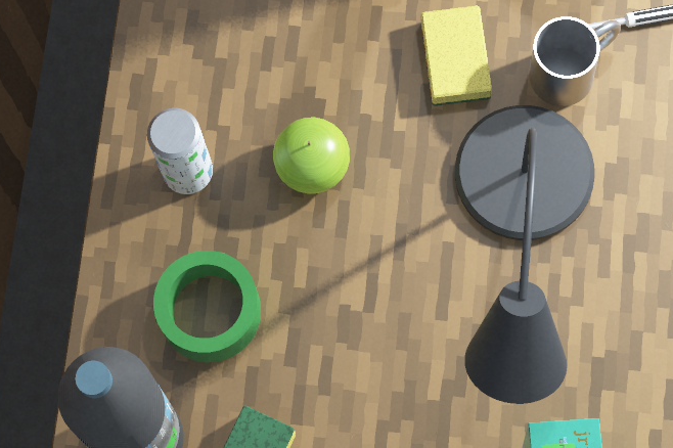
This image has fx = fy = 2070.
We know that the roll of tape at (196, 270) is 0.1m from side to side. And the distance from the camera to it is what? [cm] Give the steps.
Actual size ≈ 10.0 cm (as stated)
Endpoints: (158, 326), (254, 287)
Size in the image = √((254 − 158)² + (326 − 287)²) = 104 px
Distance from the camera = focal length × actual size / size in the image = 2070 × 10.0 / 104 = 199.0 cm
